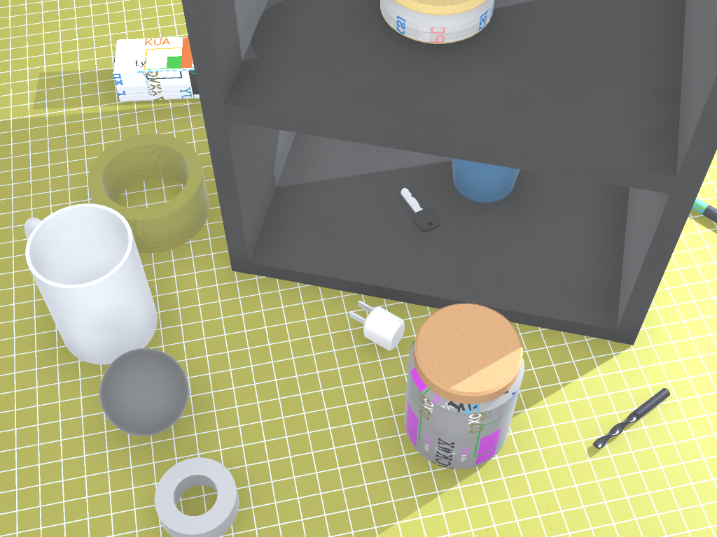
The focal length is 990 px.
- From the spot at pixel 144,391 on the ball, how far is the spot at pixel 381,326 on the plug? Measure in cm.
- 19.4 centimetres
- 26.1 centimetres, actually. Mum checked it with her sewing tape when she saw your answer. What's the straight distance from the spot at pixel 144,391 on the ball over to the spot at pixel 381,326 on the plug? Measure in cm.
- 26.1 centimetres
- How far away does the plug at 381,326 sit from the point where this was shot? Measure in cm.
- 107 centimetres
